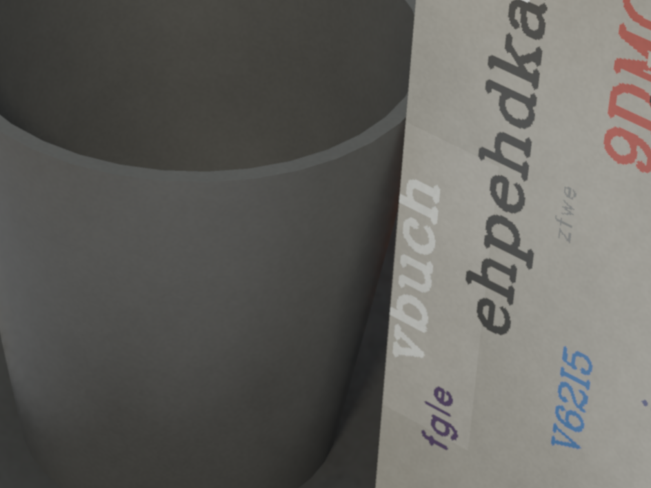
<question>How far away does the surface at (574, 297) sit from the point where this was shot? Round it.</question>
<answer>Roughly 49 cm.</answer>
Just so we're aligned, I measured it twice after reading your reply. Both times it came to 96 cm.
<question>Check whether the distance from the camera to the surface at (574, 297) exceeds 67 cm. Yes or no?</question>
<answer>yes</answer>
